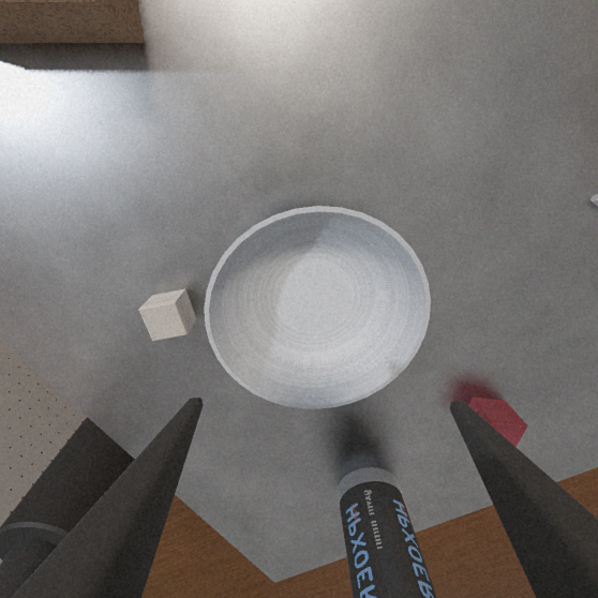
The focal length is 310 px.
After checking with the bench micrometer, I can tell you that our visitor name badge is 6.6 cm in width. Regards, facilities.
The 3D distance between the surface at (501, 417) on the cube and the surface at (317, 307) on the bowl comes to 18.3 cm.
